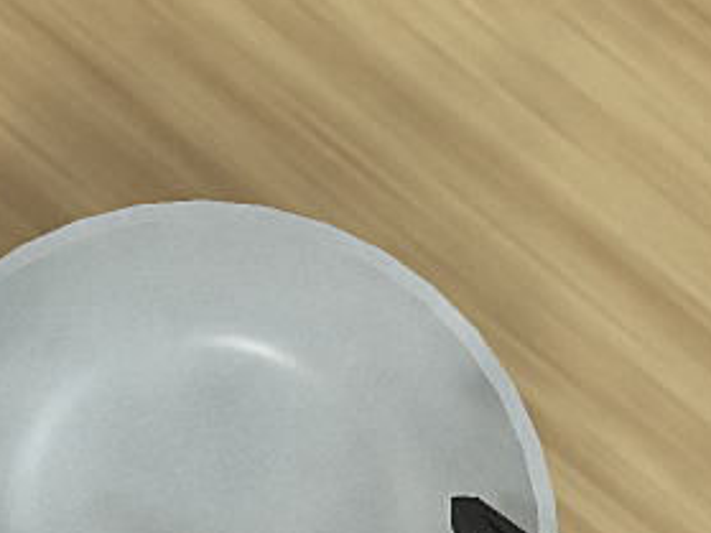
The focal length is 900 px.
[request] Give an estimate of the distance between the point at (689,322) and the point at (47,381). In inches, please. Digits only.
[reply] 5.1
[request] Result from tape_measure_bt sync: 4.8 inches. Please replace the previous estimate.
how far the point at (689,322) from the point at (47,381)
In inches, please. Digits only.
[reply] 4.8
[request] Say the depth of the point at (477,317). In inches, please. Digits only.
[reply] 6.9
